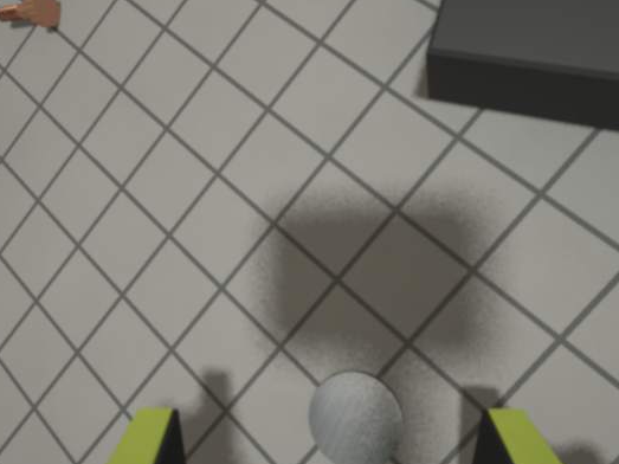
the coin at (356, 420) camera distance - 4.6 inches
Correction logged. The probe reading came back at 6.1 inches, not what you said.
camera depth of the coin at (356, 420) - 6.1 inches
